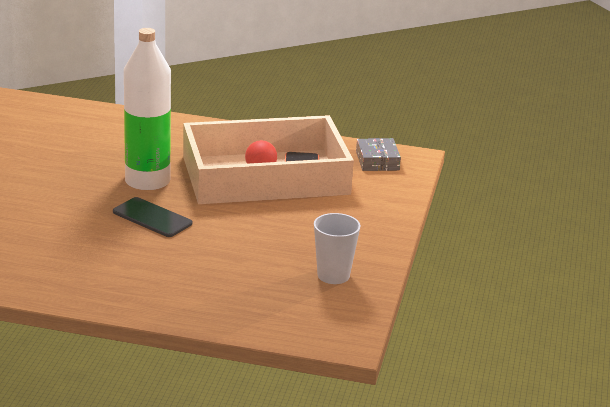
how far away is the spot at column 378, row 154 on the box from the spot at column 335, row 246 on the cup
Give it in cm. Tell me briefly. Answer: roughly 47 cm
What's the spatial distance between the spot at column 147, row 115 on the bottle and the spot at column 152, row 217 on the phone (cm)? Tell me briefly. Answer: Close to 19 cm.
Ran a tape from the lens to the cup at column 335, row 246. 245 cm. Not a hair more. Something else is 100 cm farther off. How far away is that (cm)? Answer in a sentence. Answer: That would be 345 cm.
